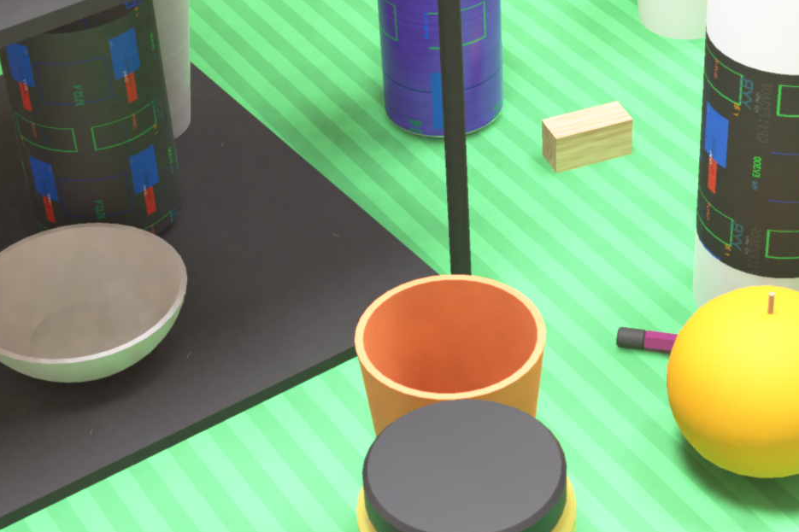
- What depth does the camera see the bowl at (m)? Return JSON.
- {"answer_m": 0.916}
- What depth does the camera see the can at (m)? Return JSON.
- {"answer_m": 0.983}
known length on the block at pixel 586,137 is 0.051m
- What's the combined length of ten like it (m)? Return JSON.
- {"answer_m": 0.51}
